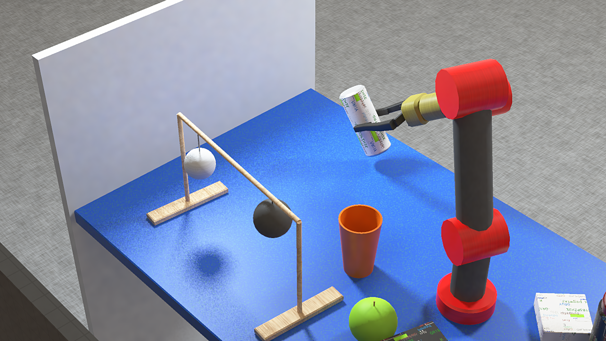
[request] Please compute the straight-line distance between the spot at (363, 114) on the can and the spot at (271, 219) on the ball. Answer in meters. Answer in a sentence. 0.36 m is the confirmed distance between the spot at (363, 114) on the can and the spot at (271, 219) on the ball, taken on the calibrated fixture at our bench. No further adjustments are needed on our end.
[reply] No need to estimate: it's 0.36 m.
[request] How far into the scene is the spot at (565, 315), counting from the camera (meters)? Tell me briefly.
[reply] Depth: 1.34 m.
